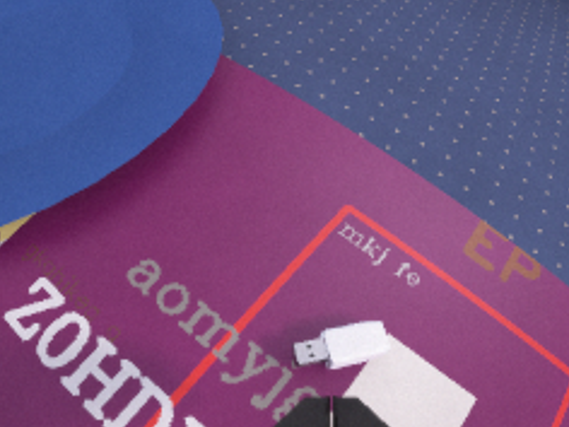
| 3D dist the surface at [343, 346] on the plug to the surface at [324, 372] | 0.5 inches. |
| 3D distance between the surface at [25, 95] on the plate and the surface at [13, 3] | 4.6 inches. |
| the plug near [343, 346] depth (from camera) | 6.5 inches. |
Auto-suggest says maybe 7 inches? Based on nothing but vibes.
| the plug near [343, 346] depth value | 6.5 inches. |
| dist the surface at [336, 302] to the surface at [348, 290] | 0.3 inches. |
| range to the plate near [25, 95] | 9.2 inches. |
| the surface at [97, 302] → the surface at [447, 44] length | 11.1 inches. |
